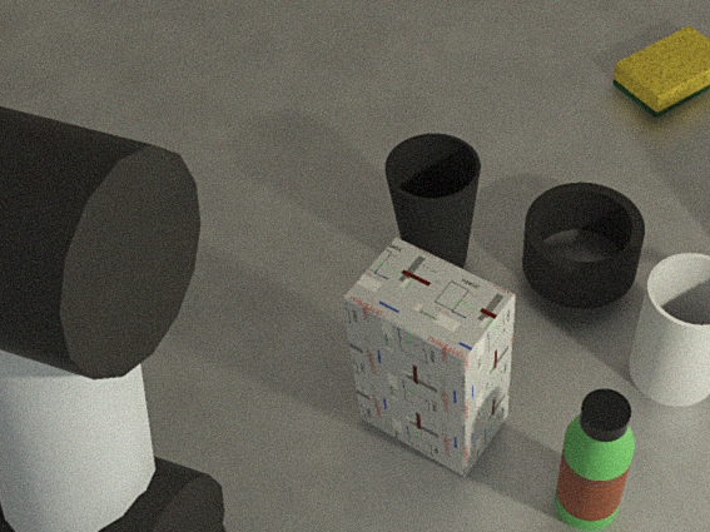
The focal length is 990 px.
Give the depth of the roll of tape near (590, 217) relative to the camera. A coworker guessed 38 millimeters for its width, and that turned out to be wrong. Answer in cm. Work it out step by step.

True size: about 9.1 cm
Edges: (523, 241), (641, 249)
Size in the image = sqrt((641 - 523)^2 + (249 - 241)^2) = 118 px
Distance from the camera = focal length * true size / size in the image = 990 * 9.1 / 118 = 76.3 cm
